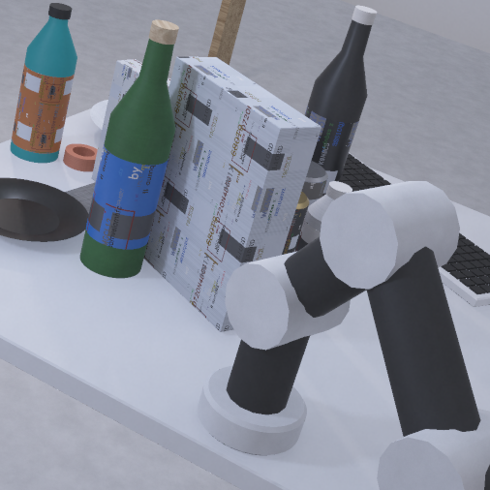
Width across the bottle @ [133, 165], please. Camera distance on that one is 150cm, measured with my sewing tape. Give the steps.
Depth ≈ 150.0 cm, as given
Endpoints: (105, 142), (168, 155)
Span in the image = √((168 - 105)² + (155 - 142)²) = 64 px
Focal length ≈ 1060 px
Physical span = depth × span in the image / focal length = 150.0 × 64 / 1060 = 9.1 cm
